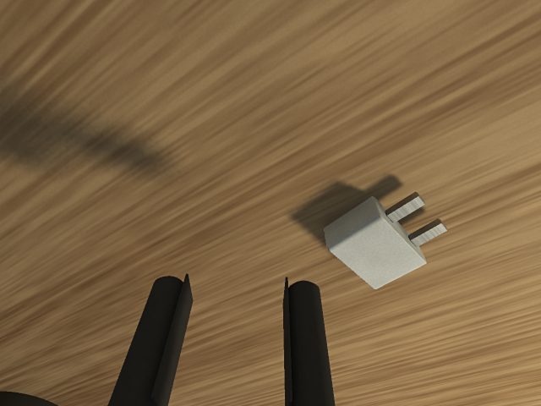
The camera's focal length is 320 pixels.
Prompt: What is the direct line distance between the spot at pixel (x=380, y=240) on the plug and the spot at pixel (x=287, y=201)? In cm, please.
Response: roughly 5 centimetres

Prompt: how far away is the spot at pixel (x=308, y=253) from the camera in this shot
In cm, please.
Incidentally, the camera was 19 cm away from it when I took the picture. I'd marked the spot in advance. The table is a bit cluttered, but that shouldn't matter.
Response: 19 centimetres from the camera.

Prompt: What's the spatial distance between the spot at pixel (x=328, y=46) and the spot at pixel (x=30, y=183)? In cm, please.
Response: 16.3 centimetres

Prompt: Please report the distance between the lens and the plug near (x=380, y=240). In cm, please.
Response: That's 15.8 centimetres.

